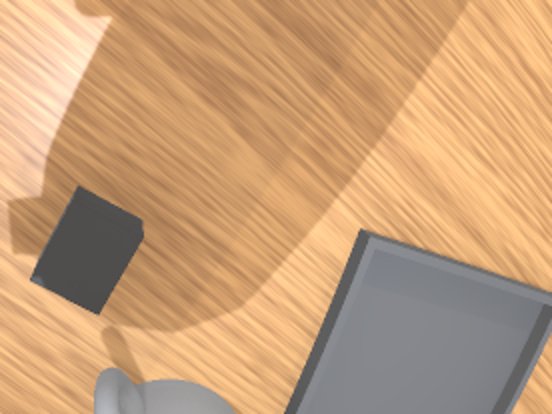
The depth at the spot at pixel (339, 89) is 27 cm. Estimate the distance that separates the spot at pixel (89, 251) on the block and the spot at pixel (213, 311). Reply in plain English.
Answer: Straight-line distance, the spot at pixel (89, 251) on the block to the spot at pixel (213, 311): 6.9 cm.
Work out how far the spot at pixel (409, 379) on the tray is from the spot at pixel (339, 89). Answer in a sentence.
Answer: The vector from the spot at pixel (409, 379) on the tray to the spot at pixel (339, 89) has a length of 14.4 cm.
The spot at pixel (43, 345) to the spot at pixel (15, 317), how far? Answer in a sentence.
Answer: The straight-line distance between the spot at pixel (43, 345) and the spot at pixel (15, 317) is 1.8 cm.
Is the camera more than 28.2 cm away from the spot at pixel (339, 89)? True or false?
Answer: false
